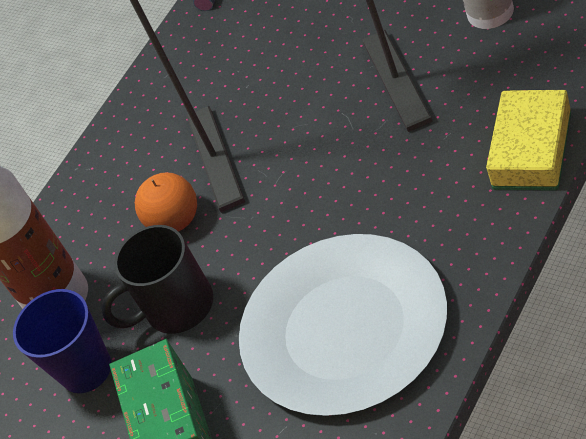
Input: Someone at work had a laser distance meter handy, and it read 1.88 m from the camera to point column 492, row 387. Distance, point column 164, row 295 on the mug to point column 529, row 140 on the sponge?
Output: 0.32 m
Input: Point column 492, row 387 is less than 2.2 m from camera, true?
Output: Yep
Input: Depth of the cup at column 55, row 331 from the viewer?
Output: 1.17 m from the camera.
